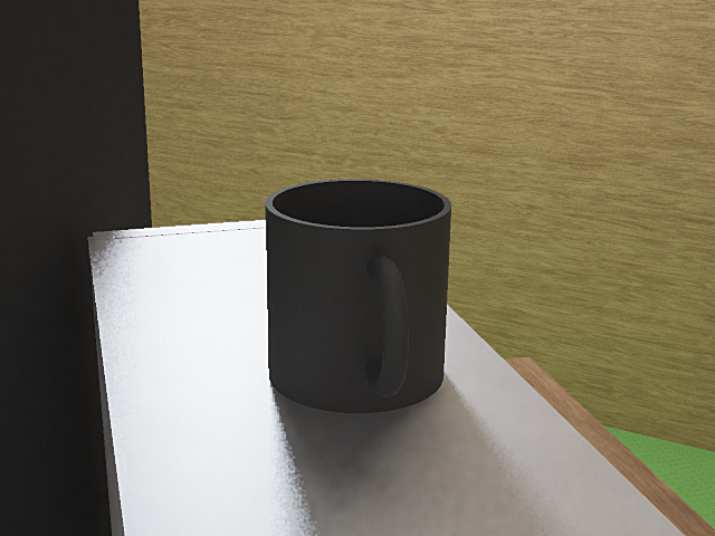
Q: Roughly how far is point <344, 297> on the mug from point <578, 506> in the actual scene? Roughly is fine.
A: 12 centimeters
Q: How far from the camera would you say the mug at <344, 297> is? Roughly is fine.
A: 40 centimeters
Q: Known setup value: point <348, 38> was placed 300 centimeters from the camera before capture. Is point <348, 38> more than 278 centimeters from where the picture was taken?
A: yes
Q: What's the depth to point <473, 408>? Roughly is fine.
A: 42 centimeters
